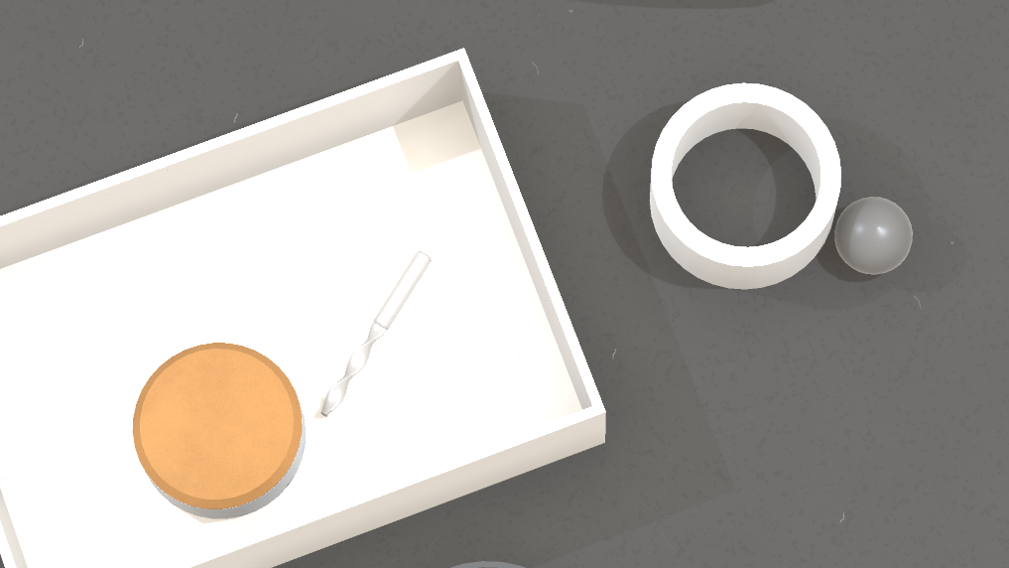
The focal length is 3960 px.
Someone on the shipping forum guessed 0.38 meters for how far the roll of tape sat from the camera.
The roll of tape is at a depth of 2.04 meters.
